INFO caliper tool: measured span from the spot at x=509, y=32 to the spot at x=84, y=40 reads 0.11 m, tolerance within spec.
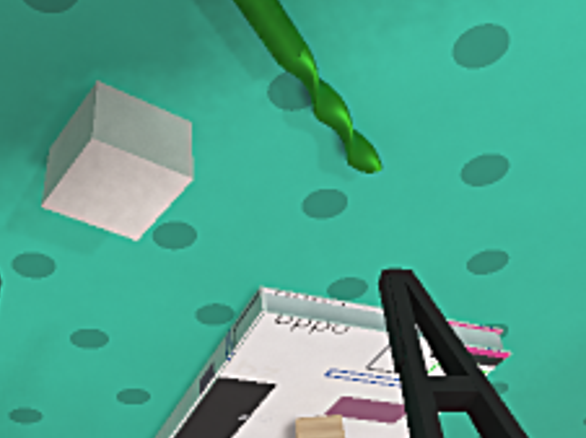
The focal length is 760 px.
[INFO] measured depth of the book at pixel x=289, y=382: 0.312 m
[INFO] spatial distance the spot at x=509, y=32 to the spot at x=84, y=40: 0.11 m
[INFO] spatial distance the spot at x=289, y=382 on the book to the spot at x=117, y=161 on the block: 0.152 m
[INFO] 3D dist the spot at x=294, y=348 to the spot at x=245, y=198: 0.077 m
